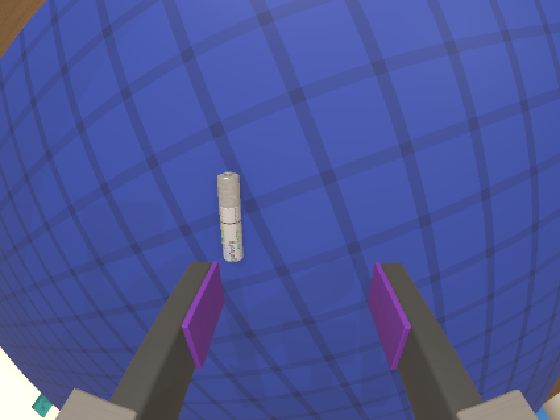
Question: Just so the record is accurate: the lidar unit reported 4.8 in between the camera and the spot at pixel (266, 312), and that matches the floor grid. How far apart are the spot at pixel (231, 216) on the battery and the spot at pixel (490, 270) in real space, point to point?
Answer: 4.8 in

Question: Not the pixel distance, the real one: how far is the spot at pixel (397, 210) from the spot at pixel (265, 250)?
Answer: 2.1 in

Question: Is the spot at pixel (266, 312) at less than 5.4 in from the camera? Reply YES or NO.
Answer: YES

